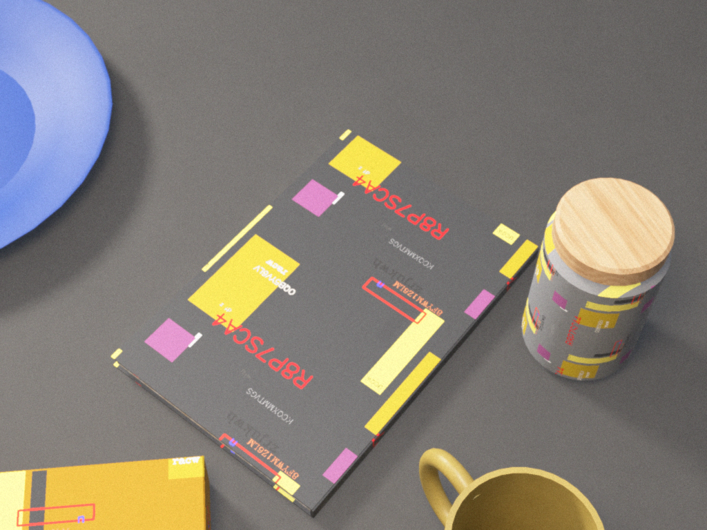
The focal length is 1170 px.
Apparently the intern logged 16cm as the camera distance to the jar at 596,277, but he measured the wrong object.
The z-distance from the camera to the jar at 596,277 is 59.8cm.
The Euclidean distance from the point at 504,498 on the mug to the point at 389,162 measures 26.3cm.
